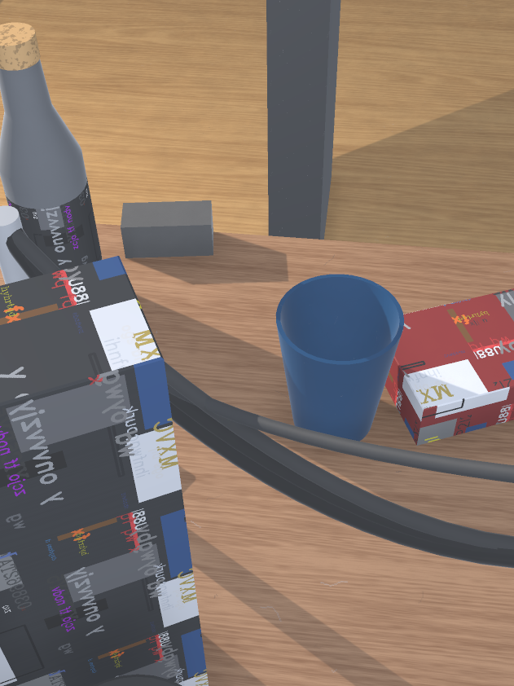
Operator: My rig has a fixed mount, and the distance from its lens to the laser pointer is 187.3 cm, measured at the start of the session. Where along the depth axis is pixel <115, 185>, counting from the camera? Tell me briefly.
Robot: 224.4 cm.
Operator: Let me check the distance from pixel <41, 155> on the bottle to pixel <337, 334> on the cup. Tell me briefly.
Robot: 23.9 cm
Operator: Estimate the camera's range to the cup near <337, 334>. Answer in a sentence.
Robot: Its depth is about 65.1 cm.
